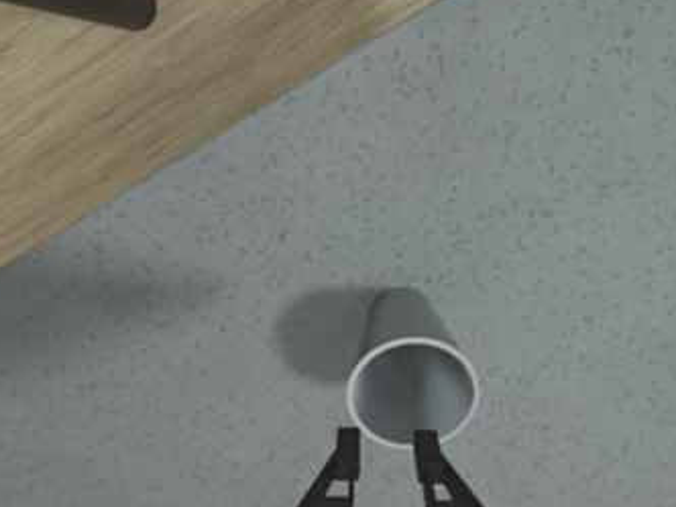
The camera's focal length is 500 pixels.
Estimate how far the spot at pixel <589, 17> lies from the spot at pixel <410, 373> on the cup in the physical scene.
9.6 inches
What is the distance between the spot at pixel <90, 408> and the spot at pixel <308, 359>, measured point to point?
7.2 inches
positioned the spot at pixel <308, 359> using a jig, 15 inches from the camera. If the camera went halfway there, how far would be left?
7.5 inches
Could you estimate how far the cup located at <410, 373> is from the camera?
13.5 inches
